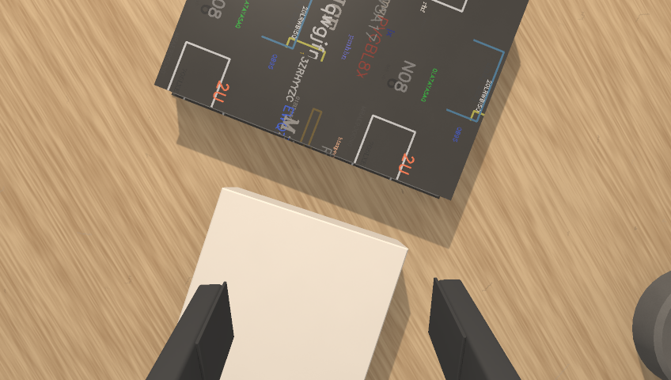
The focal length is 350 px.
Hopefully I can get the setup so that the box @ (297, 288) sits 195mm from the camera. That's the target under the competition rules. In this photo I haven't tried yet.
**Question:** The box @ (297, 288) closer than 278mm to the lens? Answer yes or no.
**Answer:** yes

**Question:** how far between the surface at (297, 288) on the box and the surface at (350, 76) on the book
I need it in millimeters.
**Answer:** 139

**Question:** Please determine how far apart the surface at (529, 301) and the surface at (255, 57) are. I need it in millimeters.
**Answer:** 258

